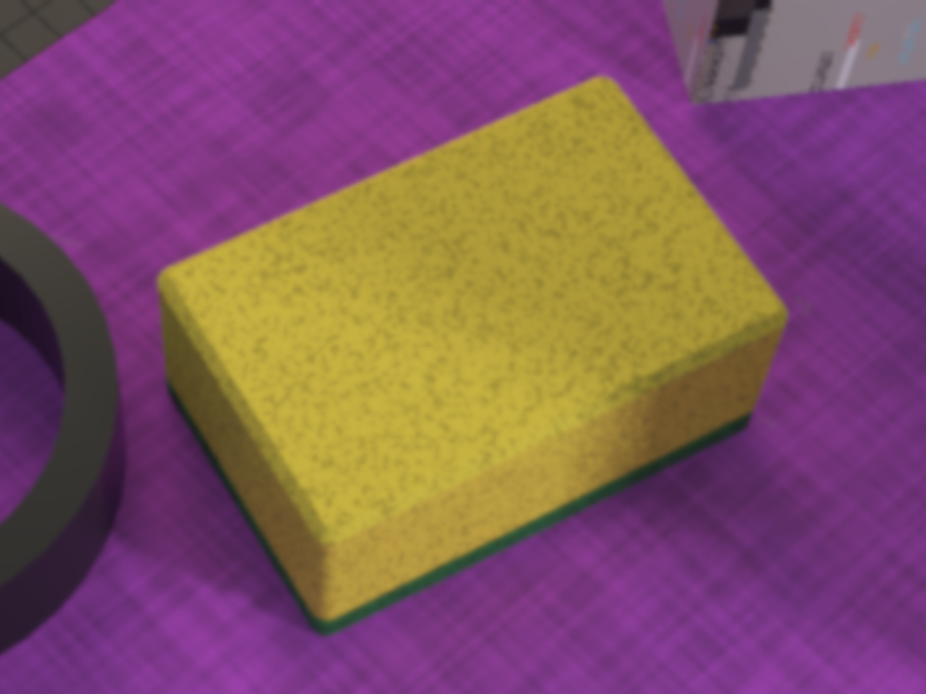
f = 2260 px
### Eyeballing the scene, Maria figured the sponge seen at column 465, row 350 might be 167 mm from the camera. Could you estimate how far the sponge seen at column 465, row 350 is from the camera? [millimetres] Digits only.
381

